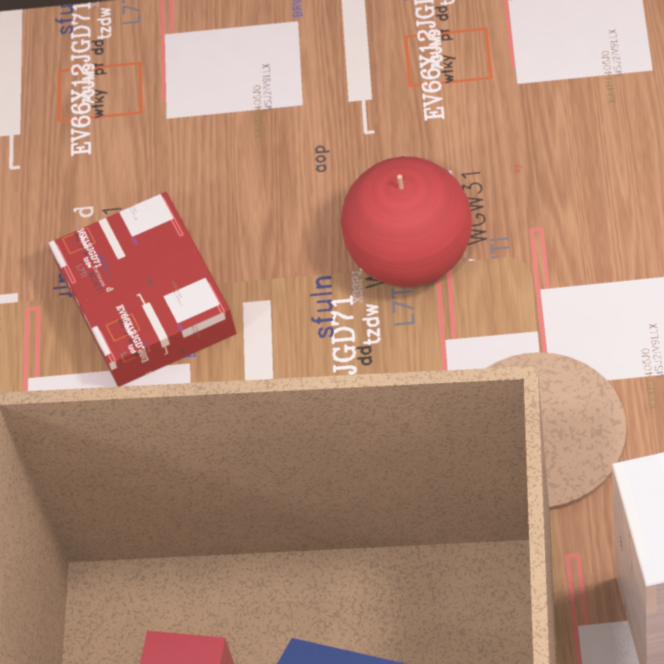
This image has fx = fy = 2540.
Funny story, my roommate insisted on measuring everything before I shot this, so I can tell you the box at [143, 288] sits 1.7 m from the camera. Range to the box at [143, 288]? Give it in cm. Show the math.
Depth ≈ 170.0 cm (from the question)
So the depth is 170.0 cm.
